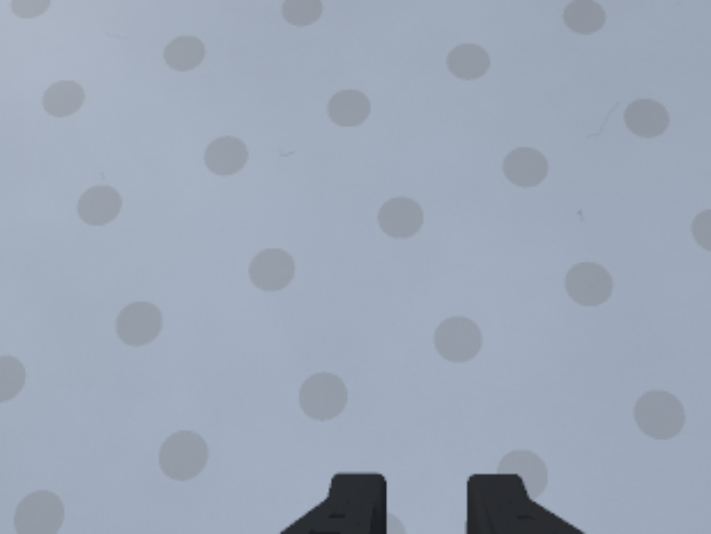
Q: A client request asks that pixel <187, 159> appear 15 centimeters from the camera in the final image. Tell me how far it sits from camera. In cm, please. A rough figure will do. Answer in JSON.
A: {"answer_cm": 20}
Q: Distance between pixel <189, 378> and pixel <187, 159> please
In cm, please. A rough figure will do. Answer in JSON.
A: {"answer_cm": 6}
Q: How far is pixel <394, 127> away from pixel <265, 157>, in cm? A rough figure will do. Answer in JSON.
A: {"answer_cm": 4}
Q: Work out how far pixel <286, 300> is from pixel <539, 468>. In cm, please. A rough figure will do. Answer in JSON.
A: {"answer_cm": 8}
